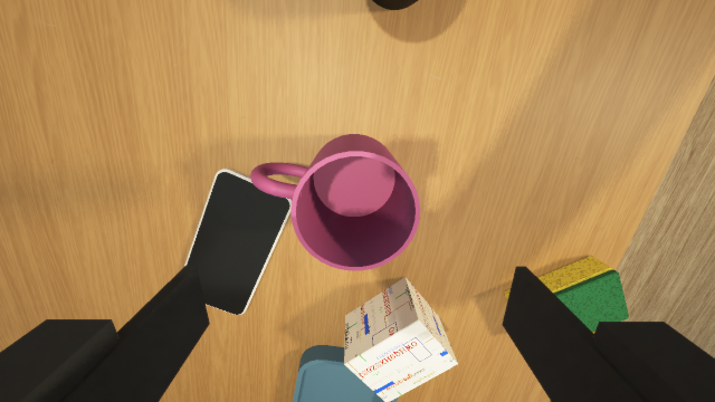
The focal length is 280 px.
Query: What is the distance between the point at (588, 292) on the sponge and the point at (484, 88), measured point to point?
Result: 219 millimetres
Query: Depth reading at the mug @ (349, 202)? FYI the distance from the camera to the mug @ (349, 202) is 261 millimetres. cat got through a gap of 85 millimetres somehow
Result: 261 millimetres
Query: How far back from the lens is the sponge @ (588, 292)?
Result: 268 millimetres
